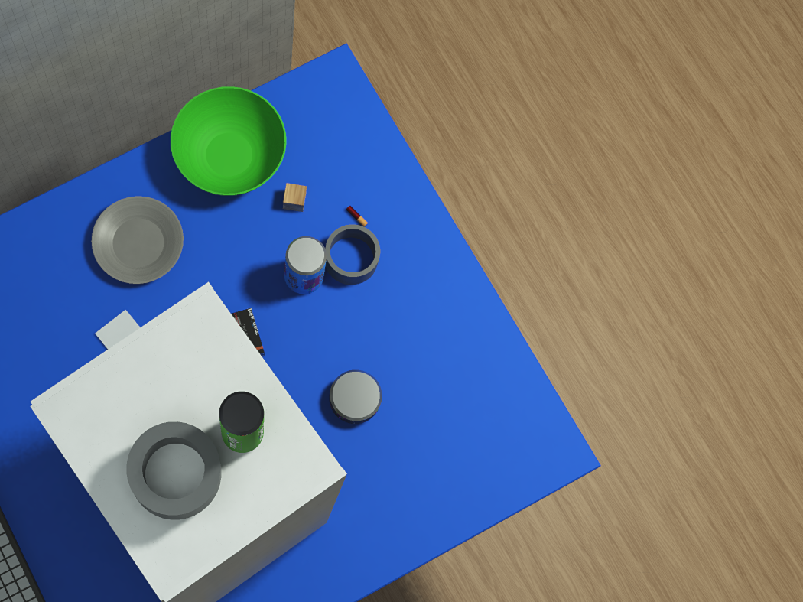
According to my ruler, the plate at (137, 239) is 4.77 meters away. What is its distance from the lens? That's 4.77 meters.
